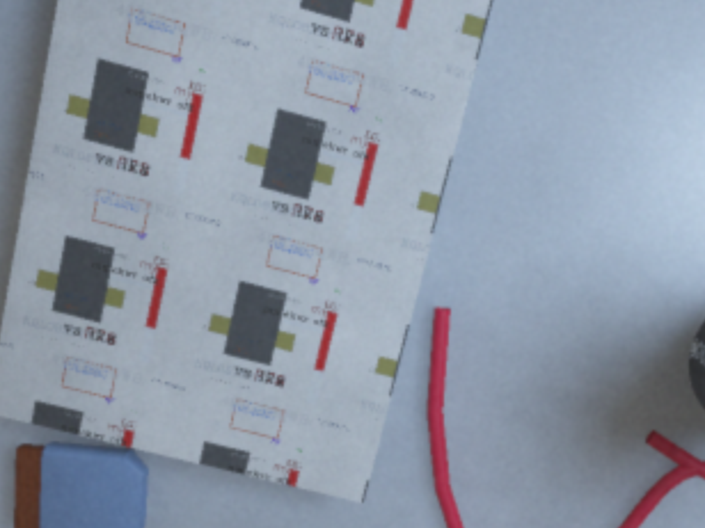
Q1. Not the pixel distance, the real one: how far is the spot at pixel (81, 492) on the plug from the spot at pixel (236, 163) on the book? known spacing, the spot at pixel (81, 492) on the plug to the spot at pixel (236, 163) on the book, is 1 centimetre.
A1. I think there's been a mix-up: it looks like 13.1 centimetres, not 1 centimetre.

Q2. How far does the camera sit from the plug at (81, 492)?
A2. 33.1 centimetres

